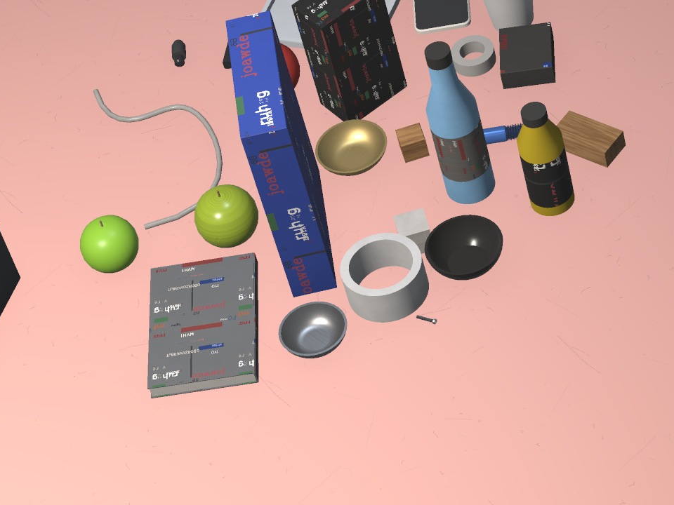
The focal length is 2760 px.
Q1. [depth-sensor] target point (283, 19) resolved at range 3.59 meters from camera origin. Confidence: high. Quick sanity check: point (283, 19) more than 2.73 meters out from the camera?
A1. Yes

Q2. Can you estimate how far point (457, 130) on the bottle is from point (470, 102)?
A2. 0.04 meters

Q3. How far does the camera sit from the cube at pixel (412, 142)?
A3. 3.36 meters

